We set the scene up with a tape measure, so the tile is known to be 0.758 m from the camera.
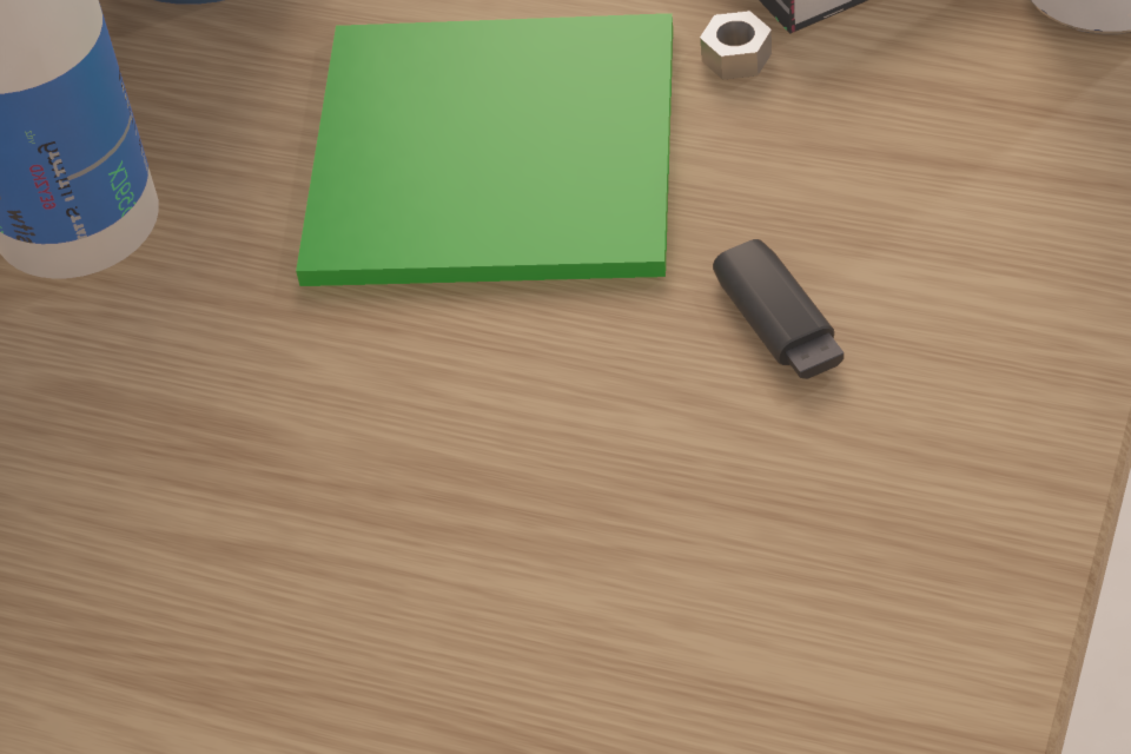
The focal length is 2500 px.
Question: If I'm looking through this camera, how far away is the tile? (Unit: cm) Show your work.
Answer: Distance ≈ 75.8 cm, as given
There's nothing to calculate: the depth is 75.8 cm.
